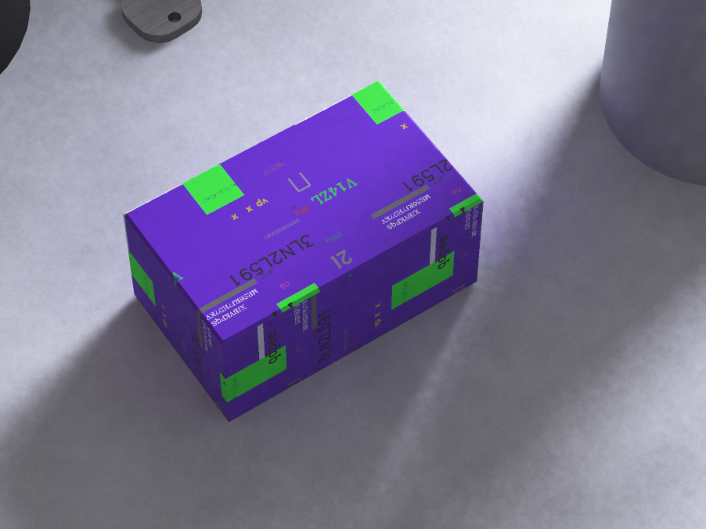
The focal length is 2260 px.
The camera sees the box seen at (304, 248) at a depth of 58.1 cm.
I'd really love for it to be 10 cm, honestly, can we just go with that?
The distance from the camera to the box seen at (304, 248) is 58.1 cm.
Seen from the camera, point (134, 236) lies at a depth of 58.9 cm.
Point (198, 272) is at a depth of 57.7 cm.
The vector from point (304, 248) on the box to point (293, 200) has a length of 1.6 cm.
